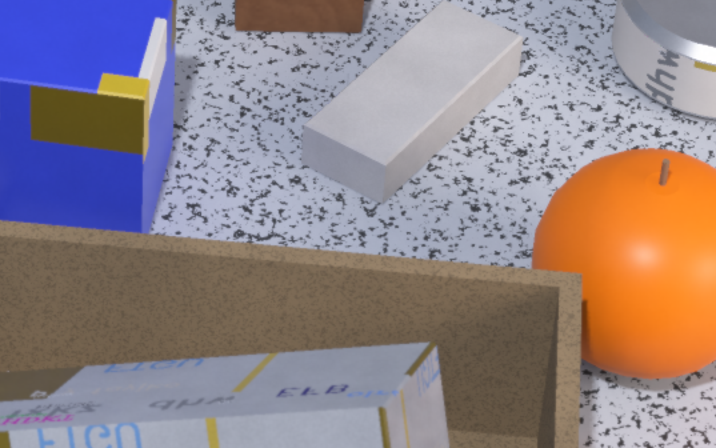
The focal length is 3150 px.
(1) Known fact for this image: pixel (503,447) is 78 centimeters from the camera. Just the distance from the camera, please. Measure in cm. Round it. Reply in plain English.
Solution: Measured from the camera, pixel (503,447) is 78 centimeters away.
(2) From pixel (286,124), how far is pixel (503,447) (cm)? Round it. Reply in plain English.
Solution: As the crow flies, pixel (286,124) to pixel (503,447) is 13 centimeters.
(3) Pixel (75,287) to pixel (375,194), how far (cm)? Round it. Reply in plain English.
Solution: As the crow flies, pixel (75,287) to pixel (375,194) is 11 centimeters.
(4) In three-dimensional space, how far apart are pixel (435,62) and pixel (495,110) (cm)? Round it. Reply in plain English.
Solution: The direct distance between pixel (435,62) and pixel (495,110) works out to 2 centimeters.
